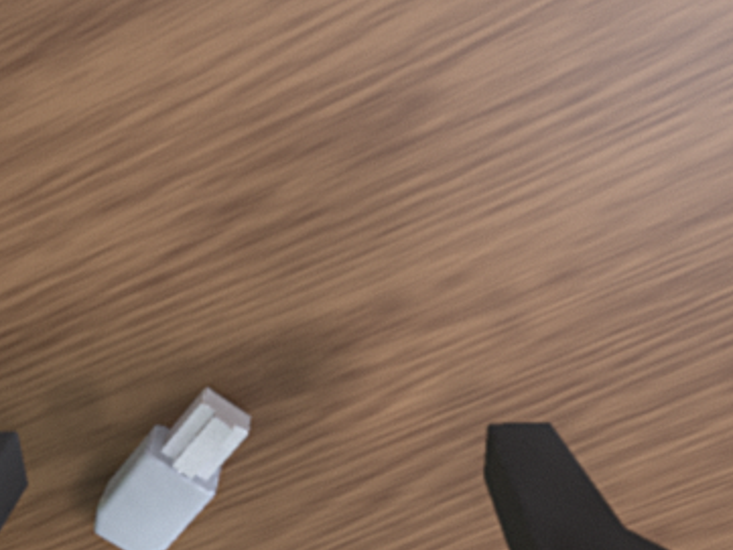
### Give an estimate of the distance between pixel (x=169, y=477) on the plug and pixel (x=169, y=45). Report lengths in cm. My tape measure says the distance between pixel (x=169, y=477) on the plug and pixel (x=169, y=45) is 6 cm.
6 cm.

